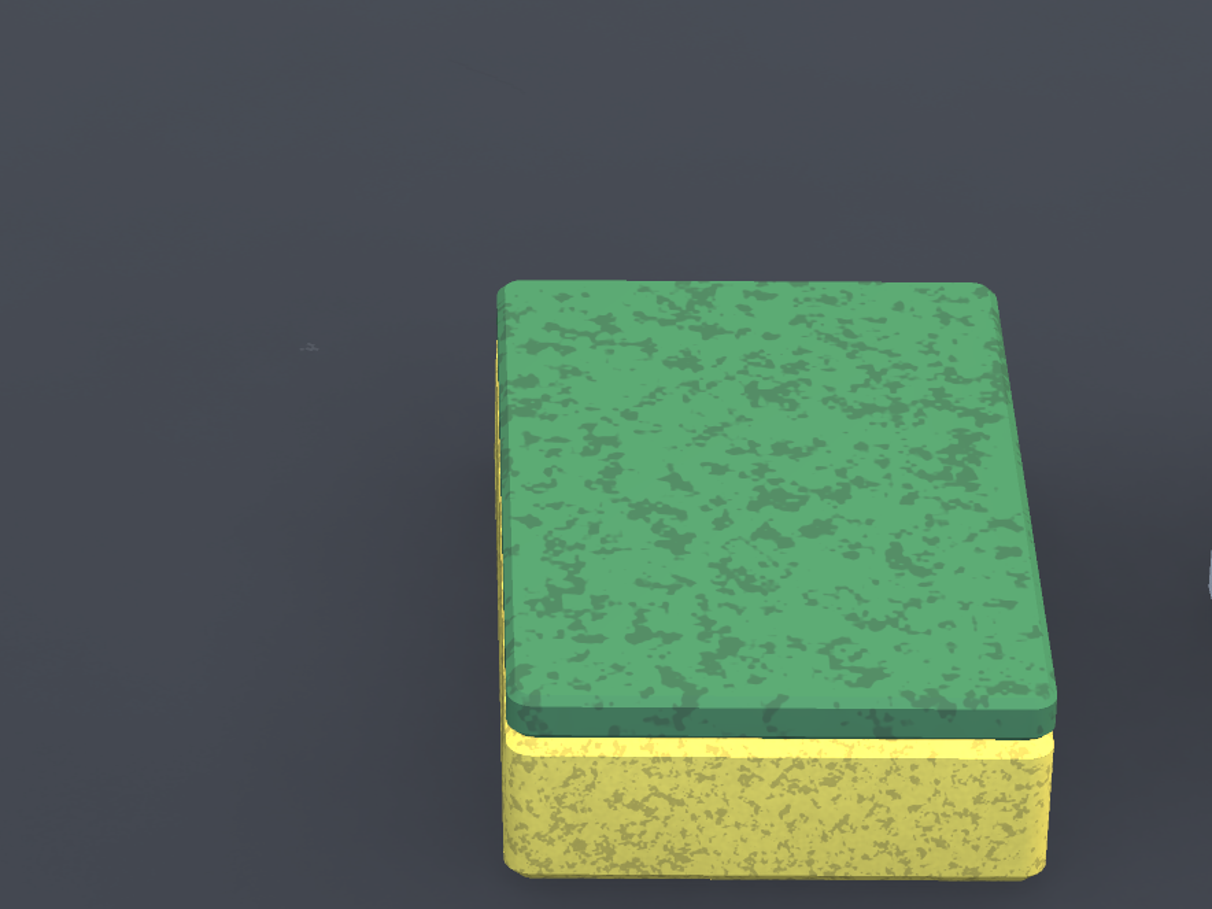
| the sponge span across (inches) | 2.6 |
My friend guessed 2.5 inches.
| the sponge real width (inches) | 2.6 |
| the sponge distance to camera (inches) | 31.4 |
